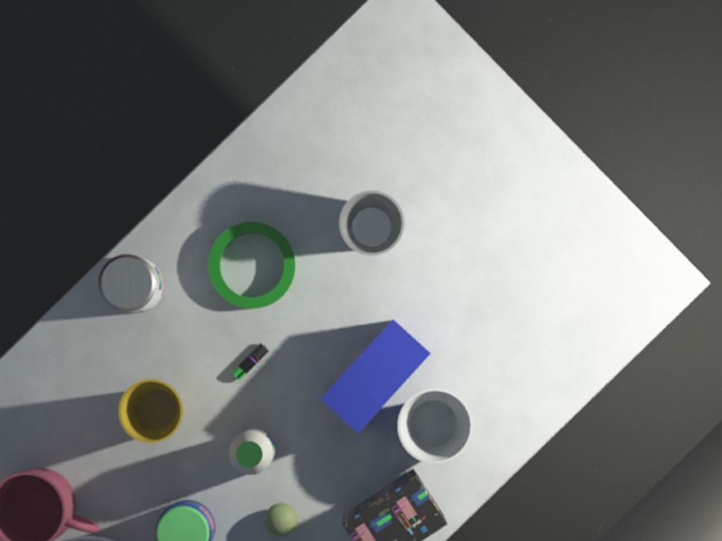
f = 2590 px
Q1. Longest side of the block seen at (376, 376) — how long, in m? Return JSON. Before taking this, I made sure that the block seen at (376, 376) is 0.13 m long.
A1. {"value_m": 0.13}

